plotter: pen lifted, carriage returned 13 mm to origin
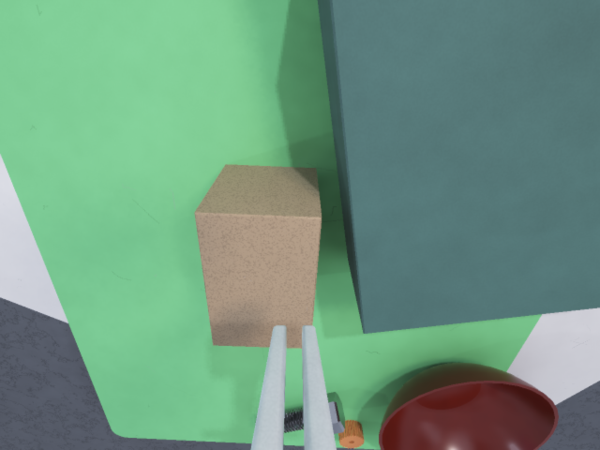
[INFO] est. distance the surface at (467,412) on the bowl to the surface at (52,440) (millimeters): 2063
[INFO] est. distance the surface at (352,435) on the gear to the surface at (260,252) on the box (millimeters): 292
